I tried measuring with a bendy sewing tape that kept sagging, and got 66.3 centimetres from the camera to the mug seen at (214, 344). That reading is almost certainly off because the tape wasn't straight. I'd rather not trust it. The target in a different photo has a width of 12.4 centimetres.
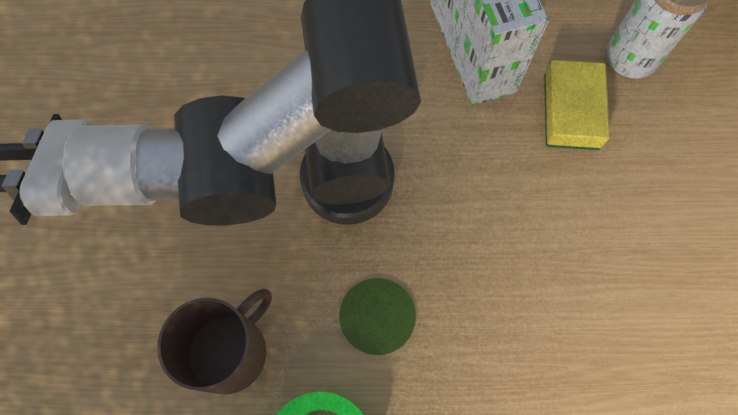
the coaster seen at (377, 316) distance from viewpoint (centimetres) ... 72.2
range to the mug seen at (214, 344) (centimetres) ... 71.2
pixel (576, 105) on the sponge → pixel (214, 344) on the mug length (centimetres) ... 51.7
